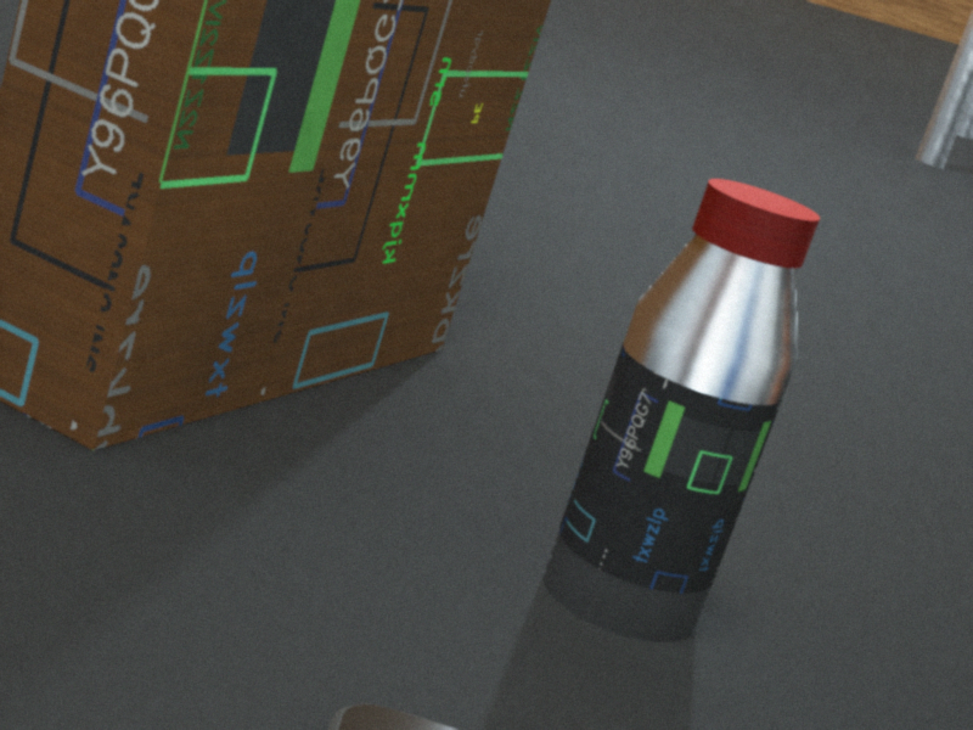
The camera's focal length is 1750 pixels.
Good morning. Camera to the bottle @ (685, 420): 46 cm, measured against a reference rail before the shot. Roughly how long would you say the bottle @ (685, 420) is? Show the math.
Distance = 46.0 cm (as stated)
Edge pixels: (608, 629), (767, 191)
Apparent size = √((767 - 608)² + (629 - 191)²) = 466 px
True size = distance · apparent size / focal length = 46.0 · 466 / 1750 = 12.2 cm
